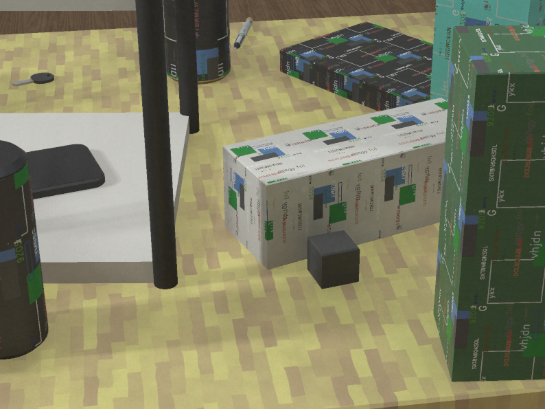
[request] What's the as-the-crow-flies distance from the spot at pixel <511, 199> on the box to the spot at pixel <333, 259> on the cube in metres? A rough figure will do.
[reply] 0.18
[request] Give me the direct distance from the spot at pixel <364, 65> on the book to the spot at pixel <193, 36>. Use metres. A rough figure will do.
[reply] 0.2
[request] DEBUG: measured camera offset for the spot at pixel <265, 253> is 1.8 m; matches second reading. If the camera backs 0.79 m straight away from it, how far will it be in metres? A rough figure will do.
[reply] 2.59
